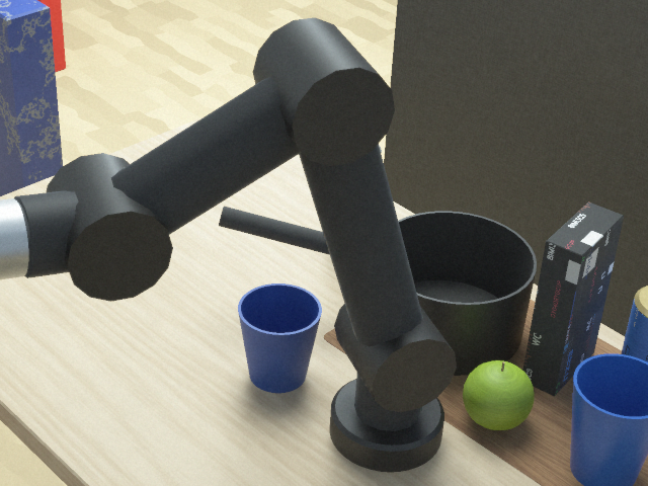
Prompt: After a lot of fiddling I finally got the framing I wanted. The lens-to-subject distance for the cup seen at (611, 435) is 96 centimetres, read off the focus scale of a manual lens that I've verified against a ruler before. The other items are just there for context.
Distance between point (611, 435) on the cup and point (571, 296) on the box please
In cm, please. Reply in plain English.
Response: Between point (611, 435) on the cup and point (571, 296) on the box, the distance is 12.9 centimetres.

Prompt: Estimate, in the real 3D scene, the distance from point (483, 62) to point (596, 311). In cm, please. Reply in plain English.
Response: A string stretched from point (483, 62) to point (596, 311) would measure 55.1 centimetres.

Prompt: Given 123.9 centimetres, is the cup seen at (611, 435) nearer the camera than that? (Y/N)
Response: Y.

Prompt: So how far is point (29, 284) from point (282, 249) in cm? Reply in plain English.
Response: A straight line from point (29, 284) to point (282, 249) would be 25 centimetres long.

